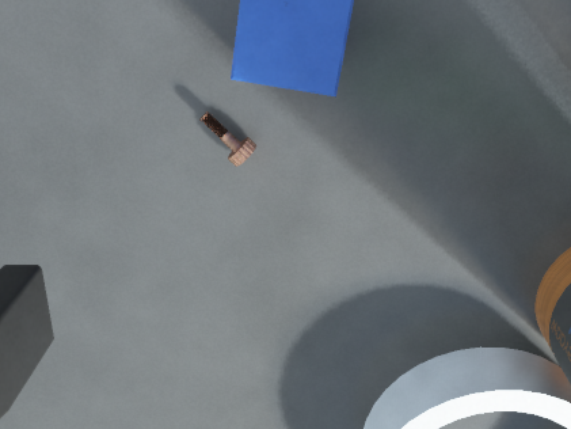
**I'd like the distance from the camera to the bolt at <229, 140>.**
20.4 centimeters

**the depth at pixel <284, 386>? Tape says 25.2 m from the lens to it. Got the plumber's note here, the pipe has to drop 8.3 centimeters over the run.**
About 25.2 centimeters, going by the photo. Is 25.2 m a typo?

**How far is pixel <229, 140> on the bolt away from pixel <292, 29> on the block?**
4.9 centimeters

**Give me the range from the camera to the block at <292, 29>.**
16.7 centimeters

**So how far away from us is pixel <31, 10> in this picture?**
19.6 centimeters

